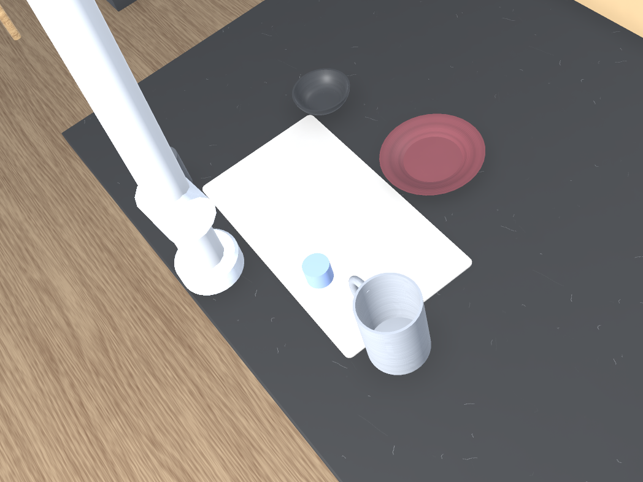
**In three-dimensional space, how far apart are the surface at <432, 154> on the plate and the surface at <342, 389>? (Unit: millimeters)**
364 mm

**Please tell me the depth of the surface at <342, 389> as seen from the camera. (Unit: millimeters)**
913 mm

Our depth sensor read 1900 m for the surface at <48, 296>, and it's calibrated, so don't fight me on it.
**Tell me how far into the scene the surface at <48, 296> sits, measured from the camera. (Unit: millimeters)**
I think there's been a mix-up: it looks like 1917 mm, not 1900 m.

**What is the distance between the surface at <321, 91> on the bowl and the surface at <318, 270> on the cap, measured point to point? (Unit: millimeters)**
343 mm

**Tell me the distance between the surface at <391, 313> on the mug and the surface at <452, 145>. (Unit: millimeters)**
283 mm

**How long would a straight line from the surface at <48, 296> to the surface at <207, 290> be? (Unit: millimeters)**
1049 mm

